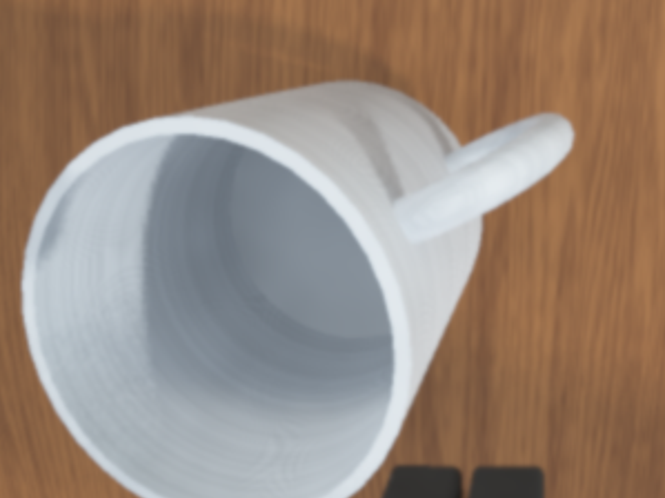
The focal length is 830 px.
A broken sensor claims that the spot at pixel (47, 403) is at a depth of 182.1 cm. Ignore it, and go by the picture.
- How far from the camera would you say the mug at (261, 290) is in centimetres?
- 28.2 cm
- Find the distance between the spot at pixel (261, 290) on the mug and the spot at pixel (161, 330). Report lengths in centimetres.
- 6.2 cm
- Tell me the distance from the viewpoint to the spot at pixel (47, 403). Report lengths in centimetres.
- 32.9 cm
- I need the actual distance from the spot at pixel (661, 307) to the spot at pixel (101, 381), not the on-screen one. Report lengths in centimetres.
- 17 cm
